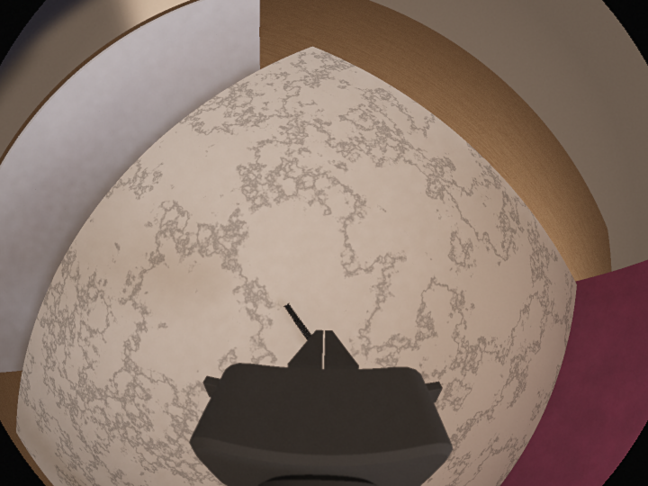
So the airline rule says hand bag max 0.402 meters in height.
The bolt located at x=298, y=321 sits 0.217 meters from the camera.
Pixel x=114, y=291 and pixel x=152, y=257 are 0.073 meters apart.
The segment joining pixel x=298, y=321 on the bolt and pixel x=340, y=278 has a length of 0.065 meters.
